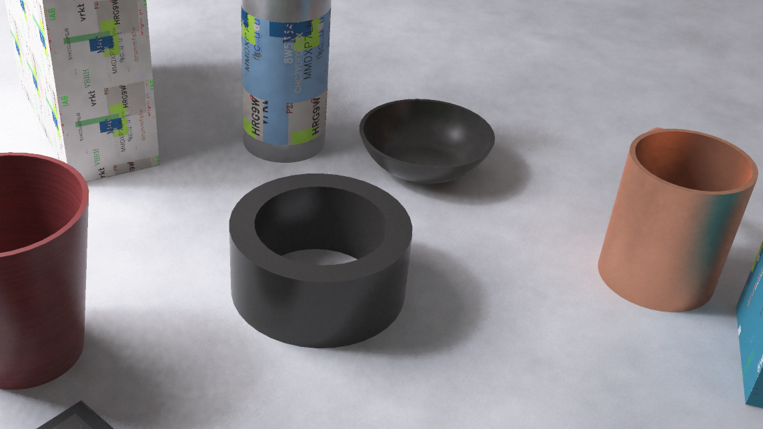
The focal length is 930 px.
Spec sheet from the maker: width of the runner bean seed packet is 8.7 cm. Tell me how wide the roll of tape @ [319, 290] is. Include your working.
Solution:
Depth ≈ 51.9 cm
Endpoints: (230, 260), (409, 260)
Span in the image = 409 - 230 = 179 px
Real span = depth * span in the image / focal length = 51.9 * 179 / 930 = 10.0 cm
